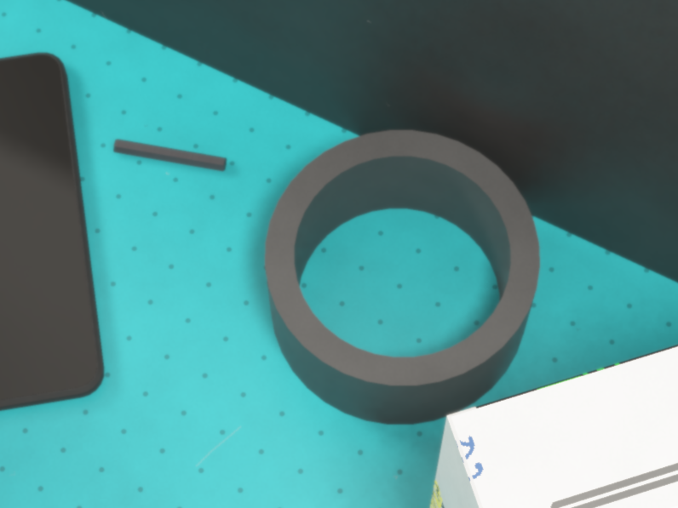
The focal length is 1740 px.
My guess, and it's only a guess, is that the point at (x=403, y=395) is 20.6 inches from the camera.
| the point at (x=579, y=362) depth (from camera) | 25.4 inches. |
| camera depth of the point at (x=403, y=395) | 23.7 inches. |
